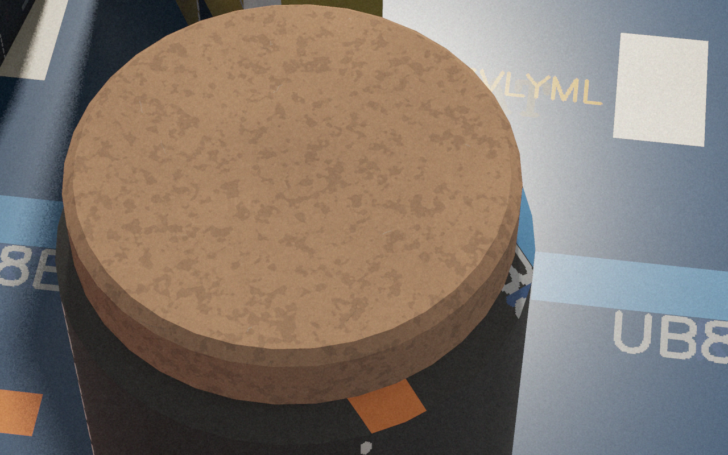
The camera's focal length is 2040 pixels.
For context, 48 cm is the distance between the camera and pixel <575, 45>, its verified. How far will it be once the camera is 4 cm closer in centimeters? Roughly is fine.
44 cm

